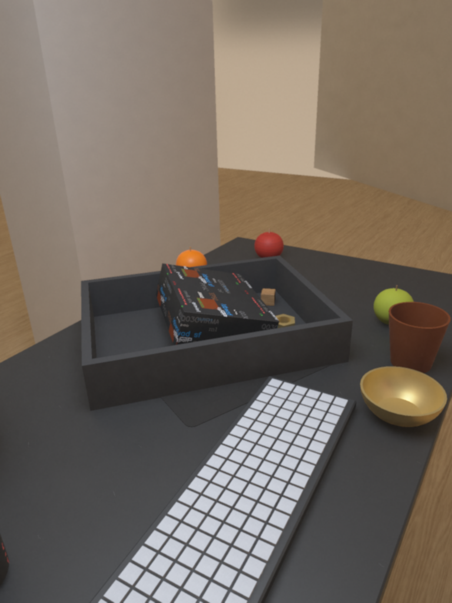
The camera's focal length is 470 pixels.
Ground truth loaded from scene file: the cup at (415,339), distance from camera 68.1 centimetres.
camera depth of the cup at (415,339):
68.1 centimetres
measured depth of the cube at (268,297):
92 centimetres
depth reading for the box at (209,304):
73.6 centimetres
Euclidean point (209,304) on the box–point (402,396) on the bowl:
31 centimetres
